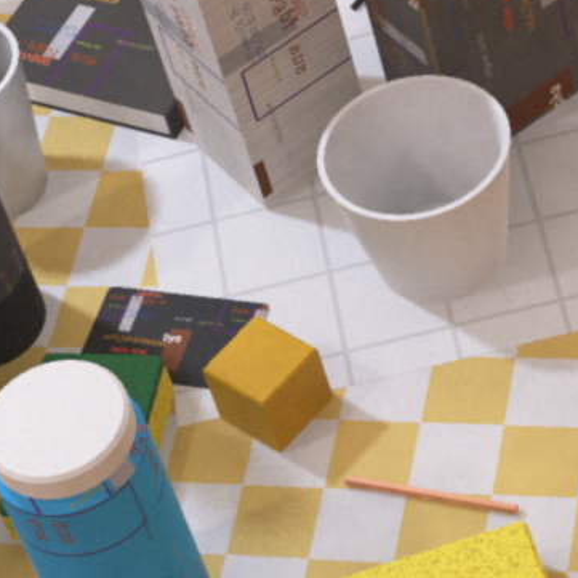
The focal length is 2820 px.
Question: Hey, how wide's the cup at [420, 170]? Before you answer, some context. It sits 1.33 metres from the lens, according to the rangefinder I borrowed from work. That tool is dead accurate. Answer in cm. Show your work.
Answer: Depth ≈ 133.0 cm (from the question)
Edge pixels: (326, 186), (508, 191)
Span in the image = sqrt((508 - 326)^2 + (191 - 186)^2) = 182 px
Actual span = depth * span in the image / focal length = 133.0 * 182 / 2820 = 8.6 cm
